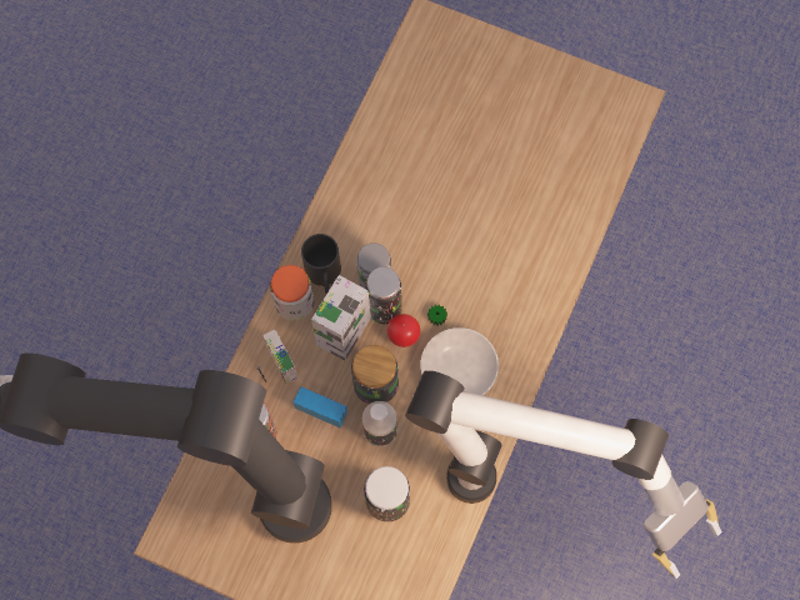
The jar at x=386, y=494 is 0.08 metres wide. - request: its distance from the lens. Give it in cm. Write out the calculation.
Actual span = 8.0 cm, as given
Edge pixels: (364, 494), (409, 494)
Span in pixels = 409 - 364 = 45 px
Focal length: about 1400 px
Distance = focal length * actual span / span in pixels = 1400 * 8.0 / 45 = 248.9 cm
